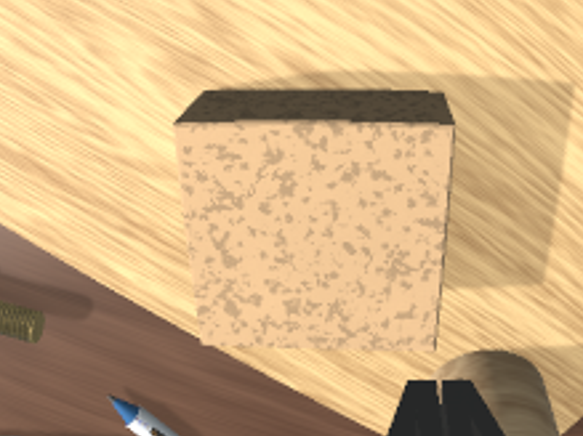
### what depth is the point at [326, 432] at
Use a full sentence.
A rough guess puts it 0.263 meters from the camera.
The distance from the camera to the point at [326, 432] is 0.232 meters.

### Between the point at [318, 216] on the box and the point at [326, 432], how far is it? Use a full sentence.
The straight-line distance between the point at [318, 216] on the box and the point at [326, 432] is 0.112 meters.

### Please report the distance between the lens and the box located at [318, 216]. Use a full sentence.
Seen from the camera, the box located at [318, 216] lies at a depth of 0.155 meters.

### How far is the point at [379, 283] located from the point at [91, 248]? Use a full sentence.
The segment joining the point at [379, 283] and the point at [91, 248] has a length of 0.099 meters.

